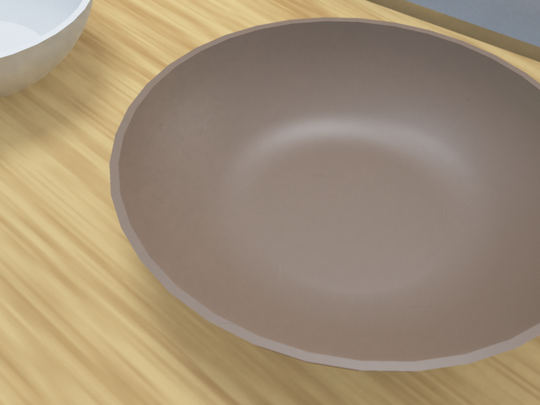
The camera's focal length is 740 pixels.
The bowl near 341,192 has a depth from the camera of 29 cm.
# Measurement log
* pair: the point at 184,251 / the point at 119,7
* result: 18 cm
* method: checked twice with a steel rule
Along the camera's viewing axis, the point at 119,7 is 38 cm out.
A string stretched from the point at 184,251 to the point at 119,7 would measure 18 cm.
